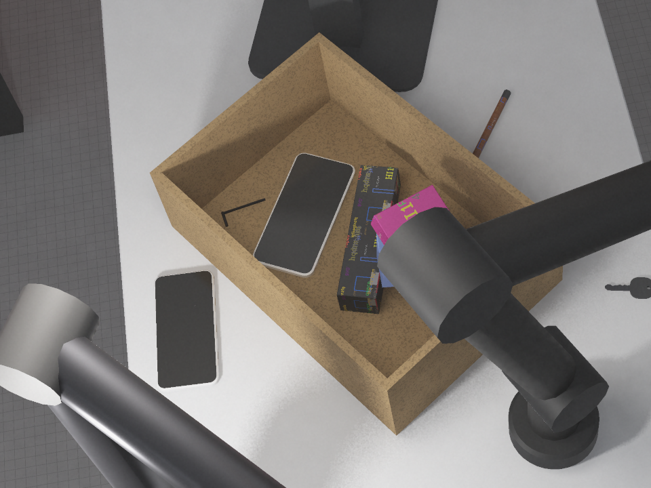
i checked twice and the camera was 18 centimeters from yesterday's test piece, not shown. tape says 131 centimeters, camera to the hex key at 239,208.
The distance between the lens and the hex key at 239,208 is 131 centimeters.
